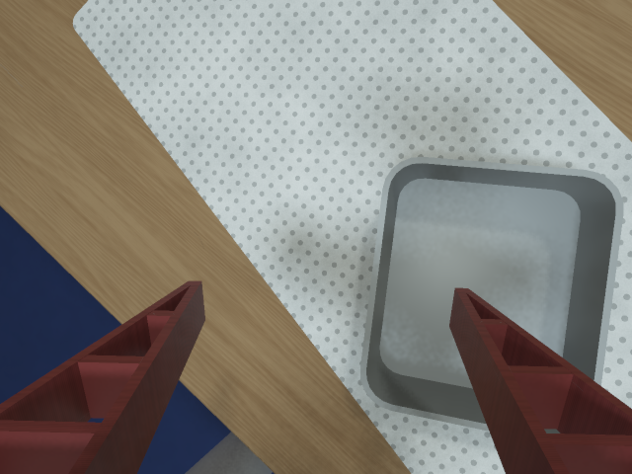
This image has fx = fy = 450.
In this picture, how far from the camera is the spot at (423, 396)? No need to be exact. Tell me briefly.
Estimated at 0.23 meters.
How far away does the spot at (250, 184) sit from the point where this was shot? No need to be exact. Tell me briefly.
0.29 meters, roughly.
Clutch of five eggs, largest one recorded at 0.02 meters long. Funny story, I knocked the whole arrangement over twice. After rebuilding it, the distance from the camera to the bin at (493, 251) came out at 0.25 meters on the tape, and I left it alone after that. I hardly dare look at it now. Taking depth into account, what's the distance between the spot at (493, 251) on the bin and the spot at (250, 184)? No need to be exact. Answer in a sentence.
I get 0.15 meters.
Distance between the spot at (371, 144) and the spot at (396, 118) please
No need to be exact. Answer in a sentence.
It comes to 0.02 meters.
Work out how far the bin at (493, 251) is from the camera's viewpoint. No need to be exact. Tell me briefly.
Using the given value, 0.25 meters.
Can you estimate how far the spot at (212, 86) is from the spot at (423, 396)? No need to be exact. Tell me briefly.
0.23 meters
